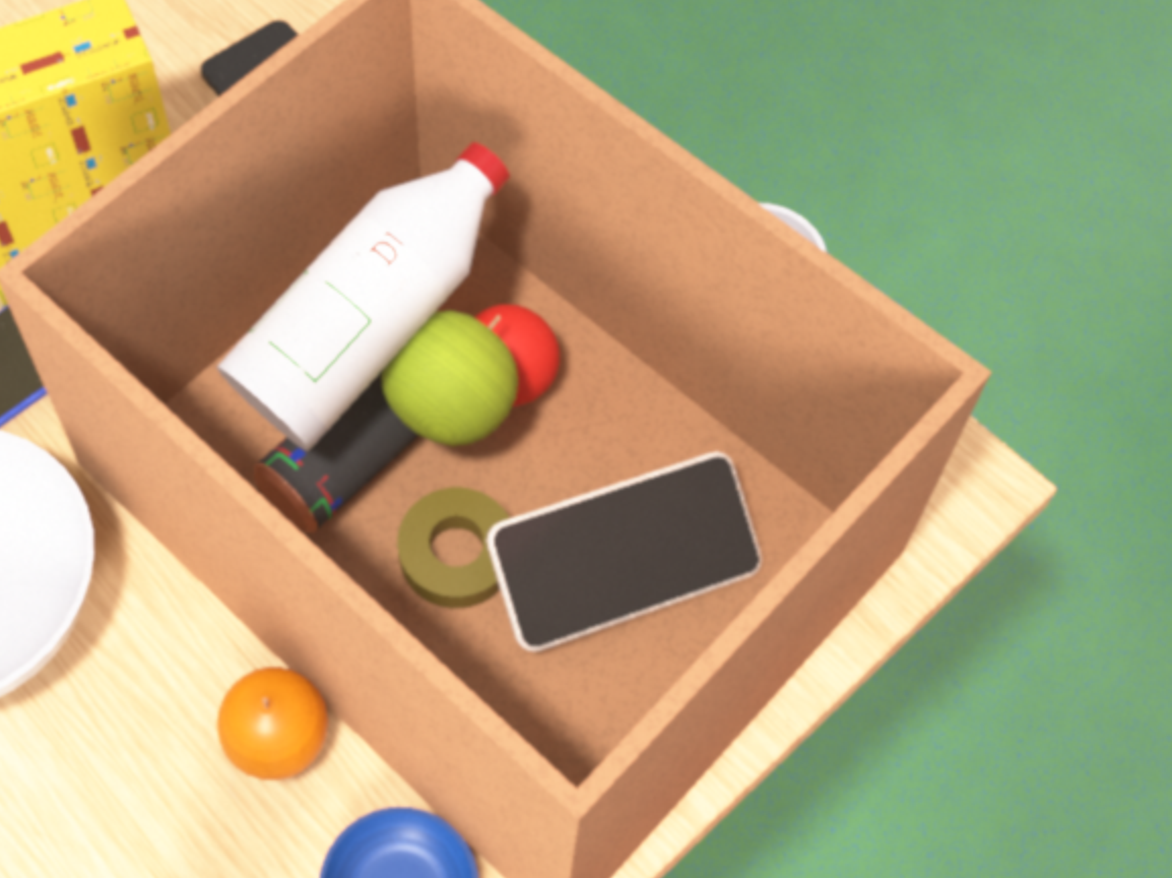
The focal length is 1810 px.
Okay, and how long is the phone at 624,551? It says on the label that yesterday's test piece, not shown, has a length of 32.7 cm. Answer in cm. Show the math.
Distance from the camera ~ 103.5 cm
Endpoints: (502, 592), (747, 510)
Size in pixels = sqrt((747 - 502)**2 + (592 - 510)**2) = 258 px
Real size = distance from the camera * size in pixels / focal length = 103.5 * 258 / 1810 = 14.8 cm
